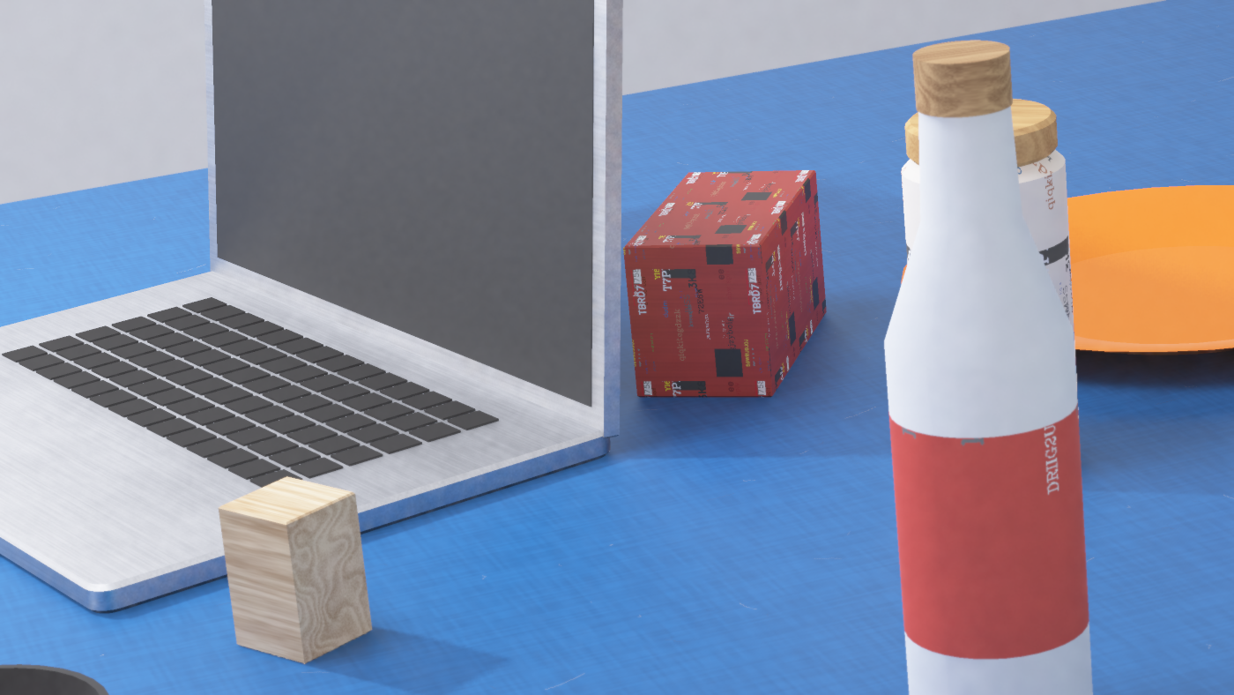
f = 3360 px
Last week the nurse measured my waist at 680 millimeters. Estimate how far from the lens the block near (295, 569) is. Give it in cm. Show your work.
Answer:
Physical size ≈ 5.0 cm
Edge pixels: (228, 579), (363, 561)
Size in the image = sqrt((363 - 228)^2 + (579 - 561)^2) = 136 px
Distance = focal length * physical size / size in the image = 3360 * 5.0 / 136 = 123.5 cm
